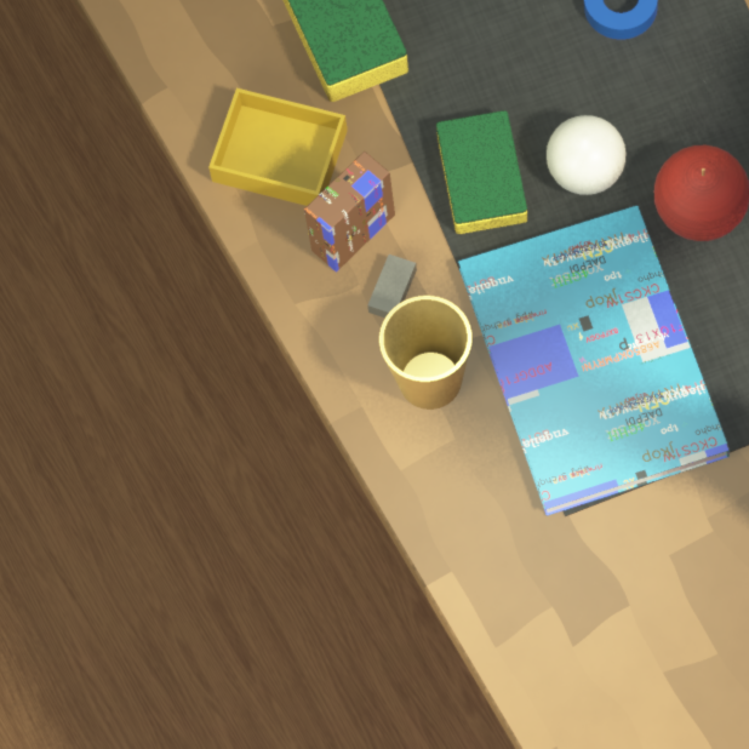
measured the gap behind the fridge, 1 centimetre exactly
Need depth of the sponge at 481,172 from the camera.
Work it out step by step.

True size ≈ 6.2 cm
Endpoints: (445, 179), (518, 165)
Size in the image = √((518 − 445)² + (179 − 165)²) = 74 px
Focal length ≈ 3740 px
Depth = focal length × true size ÷ size in the image = 3740 × 6.2 ÷ 74 = 313.4 cm
